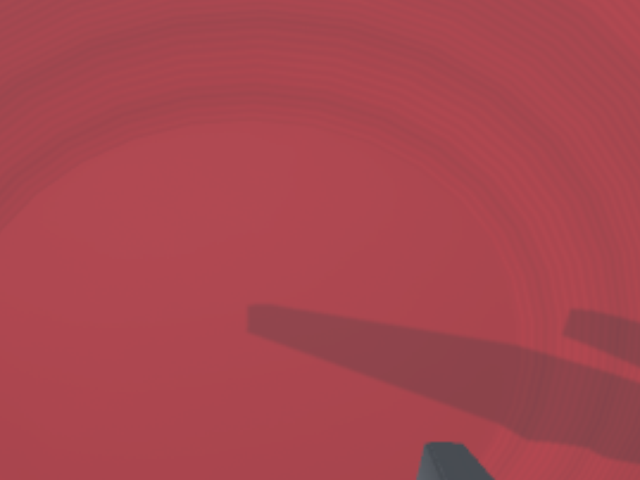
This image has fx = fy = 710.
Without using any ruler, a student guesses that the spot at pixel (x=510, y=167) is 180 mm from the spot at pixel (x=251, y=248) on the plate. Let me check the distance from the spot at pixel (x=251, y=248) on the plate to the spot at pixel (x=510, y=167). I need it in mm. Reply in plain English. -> Straight line: 52 mm.
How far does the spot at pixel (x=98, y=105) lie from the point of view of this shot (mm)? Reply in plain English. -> Somewhere near 131 mm.
